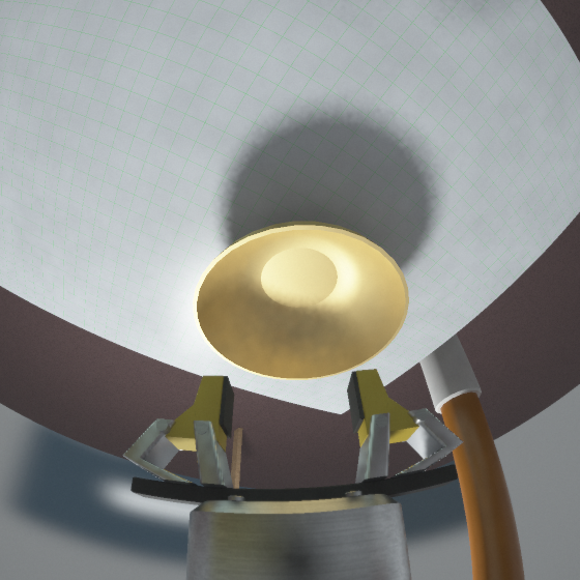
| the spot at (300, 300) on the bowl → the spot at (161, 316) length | 15.5cm |
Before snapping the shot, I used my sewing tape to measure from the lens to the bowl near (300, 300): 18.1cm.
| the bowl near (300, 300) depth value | 18.1cm |
